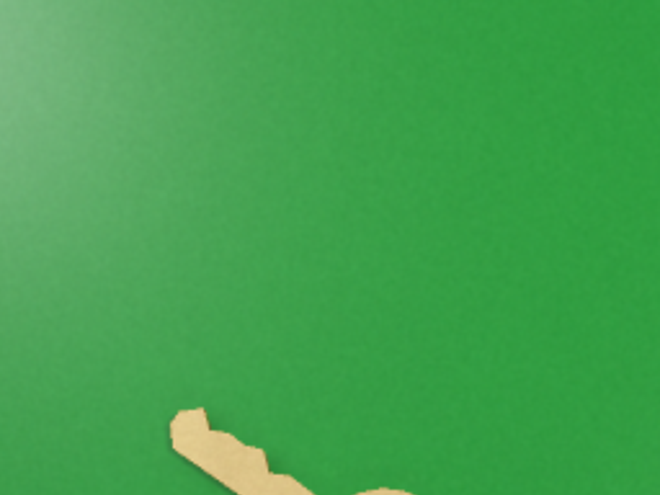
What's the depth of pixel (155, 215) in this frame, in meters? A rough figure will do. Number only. 0.26
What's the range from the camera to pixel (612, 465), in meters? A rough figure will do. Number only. 0.23
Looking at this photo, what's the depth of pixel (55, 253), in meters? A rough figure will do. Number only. 0.26
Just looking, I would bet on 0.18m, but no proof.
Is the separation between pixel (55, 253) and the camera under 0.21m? nope
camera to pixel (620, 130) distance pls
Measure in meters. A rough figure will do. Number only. 0.25
